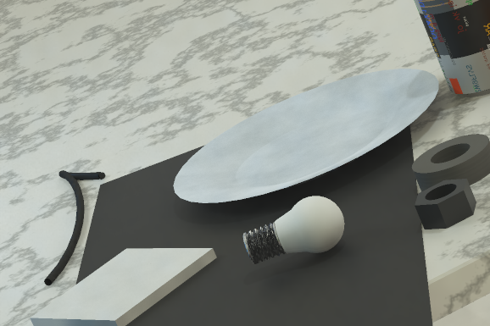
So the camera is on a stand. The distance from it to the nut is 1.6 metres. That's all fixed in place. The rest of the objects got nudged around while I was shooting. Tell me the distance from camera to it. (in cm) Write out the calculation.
Depth = 160.0 cm (your figure)
So the depth is 160.0 cm.
